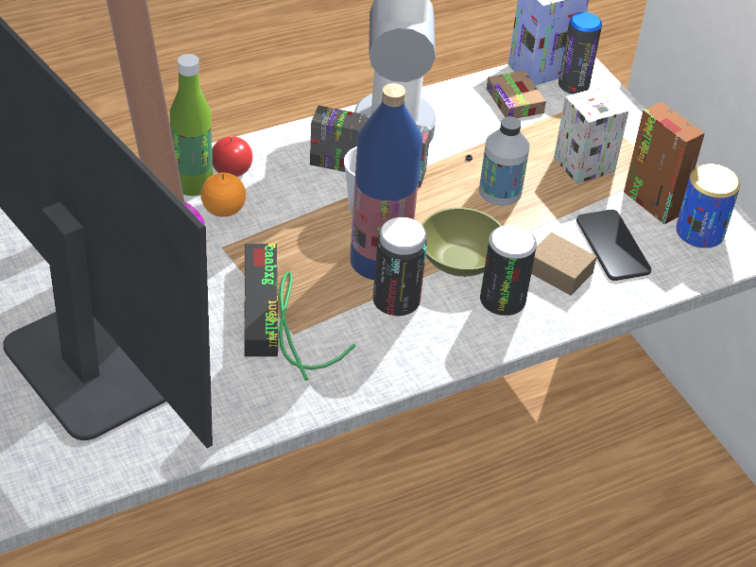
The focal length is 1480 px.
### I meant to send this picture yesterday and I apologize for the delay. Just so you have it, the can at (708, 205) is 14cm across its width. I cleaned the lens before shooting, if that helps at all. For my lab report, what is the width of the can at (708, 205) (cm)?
14cm.

